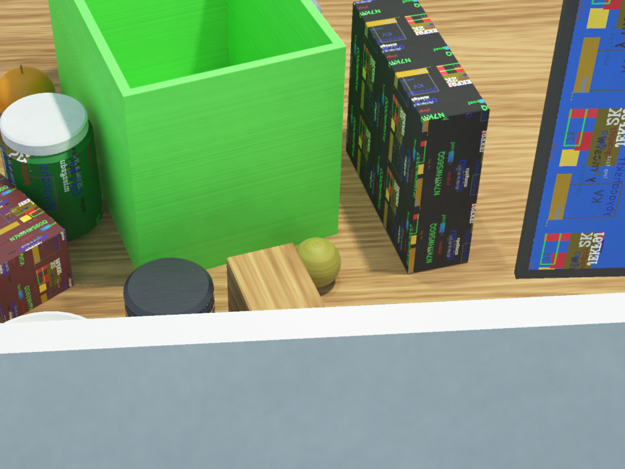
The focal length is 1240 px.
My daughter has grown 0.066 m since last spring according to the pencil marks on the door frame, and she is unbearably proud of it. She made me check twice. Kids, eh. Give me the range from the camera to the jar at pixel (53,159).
~1.129 m
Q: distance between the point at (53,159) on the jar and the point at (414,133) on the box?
~0.33 m
